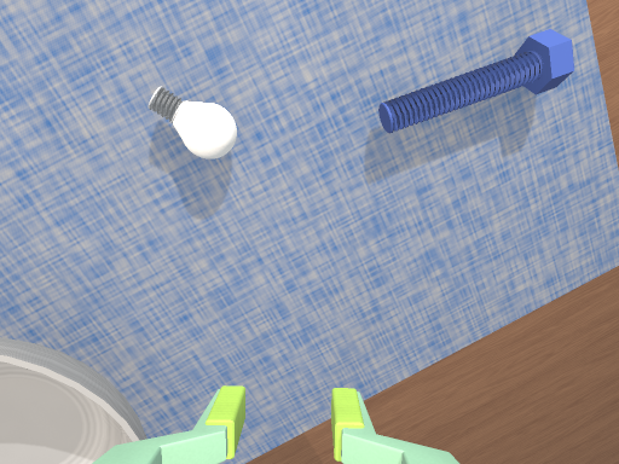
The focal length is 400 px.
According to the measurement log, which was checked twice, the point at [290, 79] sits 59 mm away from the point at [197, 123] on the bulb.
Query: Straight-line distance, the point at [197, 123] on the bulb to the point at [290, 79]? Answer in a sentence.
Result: Going straight from the point at [197, 123] on the bulb to the point at [290, 79] covers 59 mm.
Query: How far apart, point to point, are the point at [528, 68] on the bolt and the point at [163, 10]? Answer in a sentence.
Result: The segment joining the point at [528, 68] on the bolt and the point at [163, 10] has a length of 190 mm.
